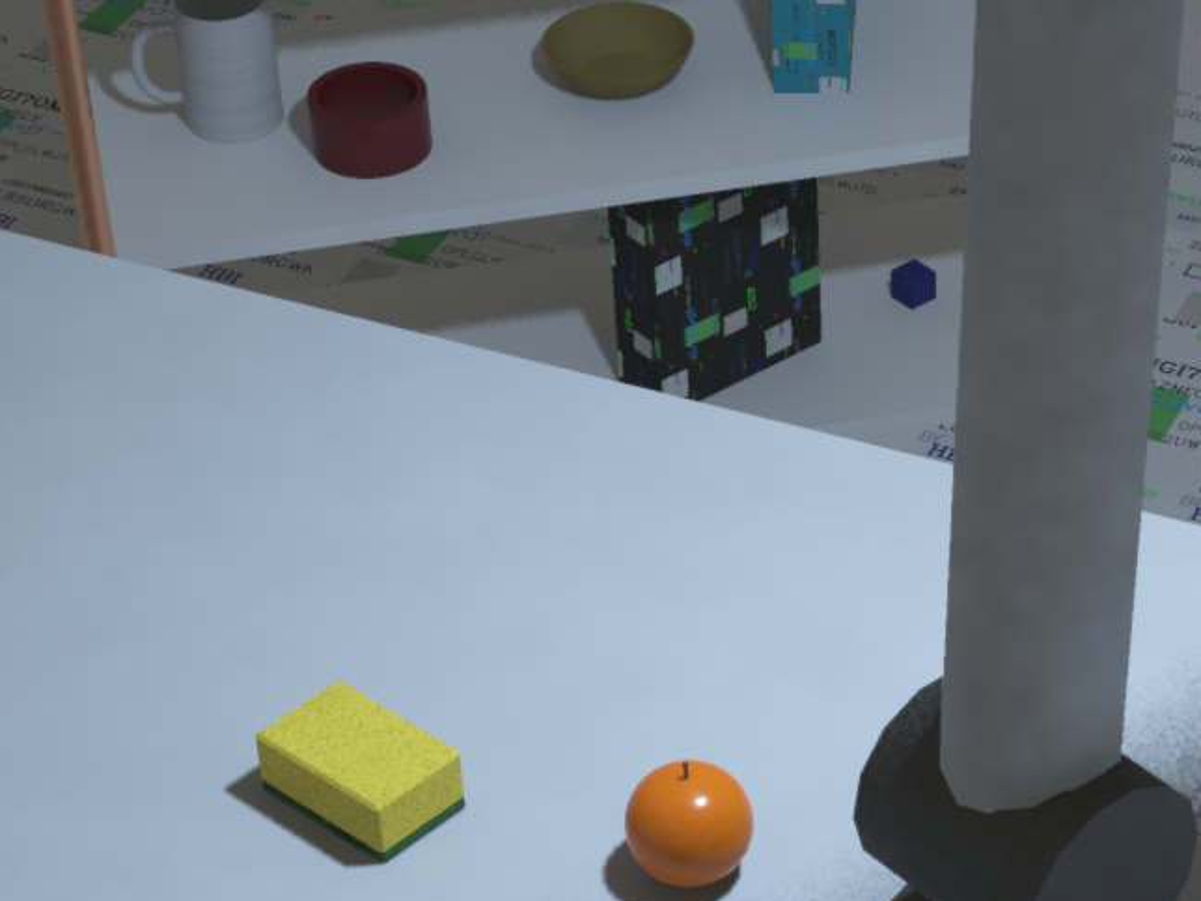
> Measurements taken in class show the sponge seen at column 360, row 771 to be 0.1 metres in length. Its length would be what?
0.1 metres.
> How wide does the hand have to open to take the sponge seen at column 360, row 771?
Approx. 0.07 metres.
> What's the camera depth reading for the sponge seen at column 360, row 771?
Approx. 2.01 metres.
